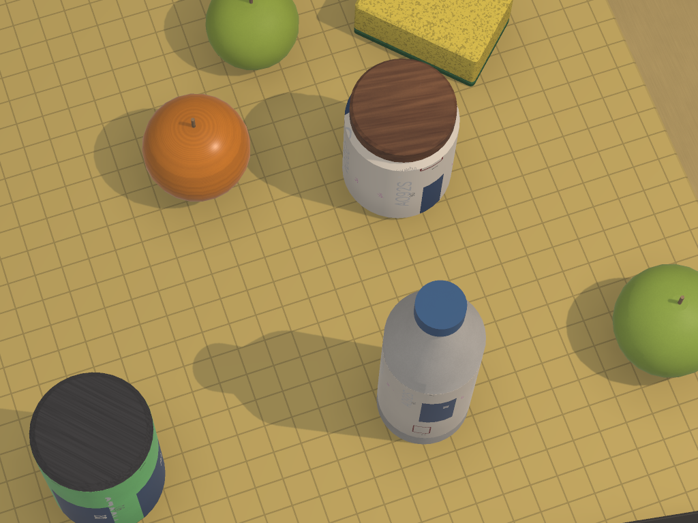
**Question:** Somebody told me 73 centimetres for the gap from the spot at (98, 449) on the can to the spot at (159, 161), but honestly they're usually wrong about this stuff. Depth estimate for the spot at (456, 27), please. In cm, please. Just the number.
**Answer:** 130.9

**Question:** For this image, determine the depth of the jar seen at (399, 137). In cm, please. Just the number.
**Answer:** 120.8

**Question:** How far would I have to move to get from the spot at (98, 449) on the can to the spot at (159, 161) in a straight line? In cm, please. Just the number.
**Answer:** 22.2

